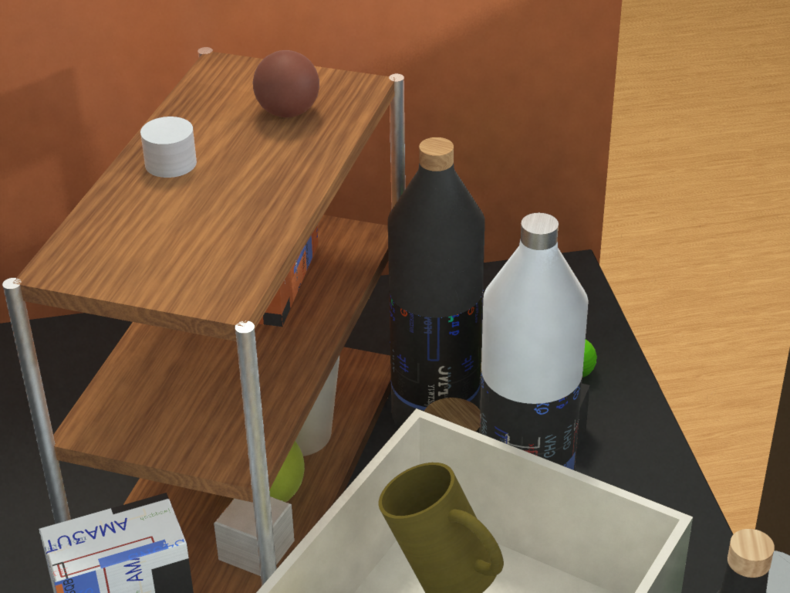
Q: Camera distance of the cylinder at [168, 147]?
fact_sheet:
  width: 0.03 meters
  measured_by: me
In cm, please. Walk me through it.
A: Actual size ≈ 3.0 cm (given)
Endpoints: (142, 150), (194, 143)
Apparent size = √((194 − 142)² + (150 − 143)²) = 52 px
Focal length ≈ 1510 px
Distance = focal length × actual size / apparent size = 1510 × 3.0 / 52 = 87.1 cm
